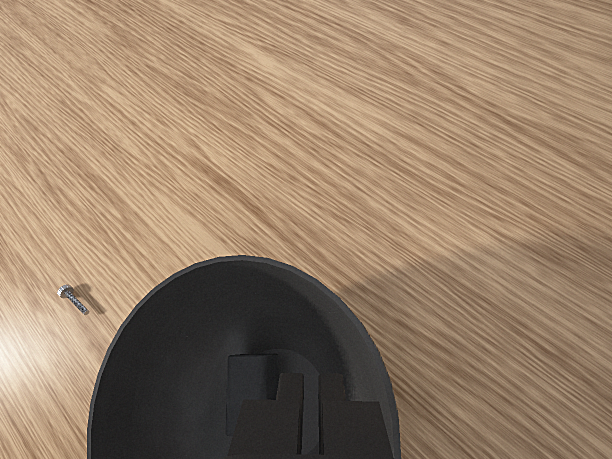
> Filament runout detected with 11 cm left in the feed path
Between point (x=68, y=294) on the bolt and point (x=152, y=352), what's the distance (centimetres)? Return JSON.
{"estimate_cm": 14}
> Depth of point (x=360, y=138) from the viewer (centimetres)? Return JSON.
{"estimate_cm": 29.9}
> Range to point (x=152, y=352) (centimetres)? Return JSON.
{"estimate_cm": 25.9}
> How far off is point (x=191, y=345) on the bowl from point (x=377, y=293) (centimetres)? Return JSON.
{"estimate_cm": 13.4}
